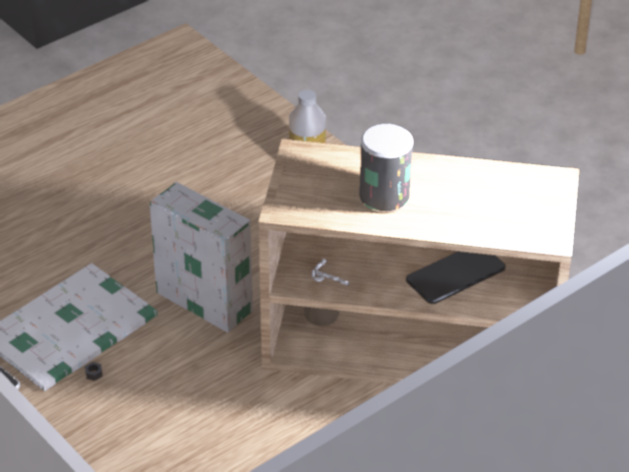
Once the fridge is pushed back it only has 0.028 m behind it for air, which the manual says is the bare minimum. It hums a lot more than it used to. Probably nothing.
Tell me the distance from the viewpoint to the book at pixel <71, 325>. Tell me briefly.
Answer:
2.89 m from the camera.
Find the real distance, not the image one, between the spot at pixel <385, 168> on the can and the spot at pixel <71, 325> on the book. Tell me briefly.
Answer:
About 0.61 m, straight-line.
